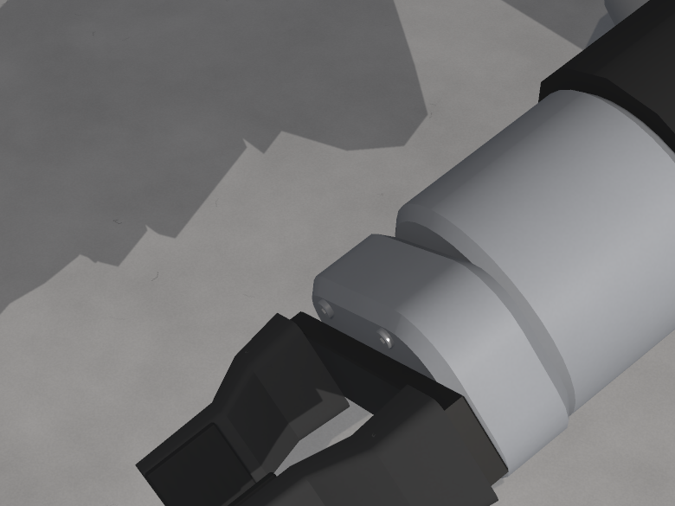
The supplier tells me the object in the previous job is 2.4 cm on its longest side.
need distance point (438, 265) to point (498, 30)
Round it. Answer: 35 cm
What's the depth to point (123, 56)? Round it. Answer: 64 cm
